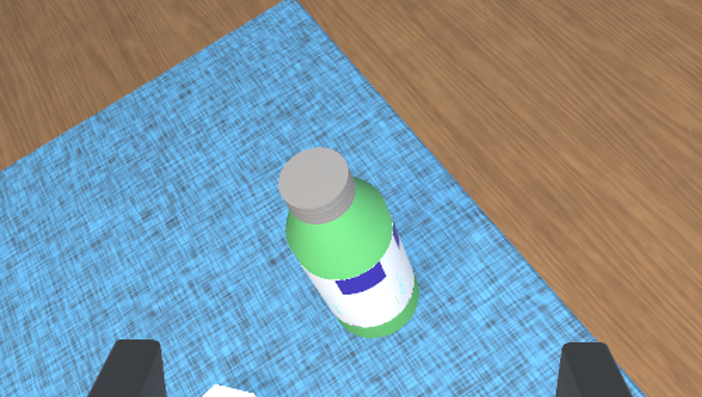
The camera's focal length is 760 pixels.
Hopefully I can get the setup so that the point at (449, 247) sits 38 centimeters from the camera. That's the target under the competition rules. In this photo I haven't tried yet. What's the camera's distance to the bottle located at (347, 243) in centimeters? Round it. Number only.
32

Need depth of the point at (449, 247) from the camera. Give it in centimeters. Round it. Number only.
41

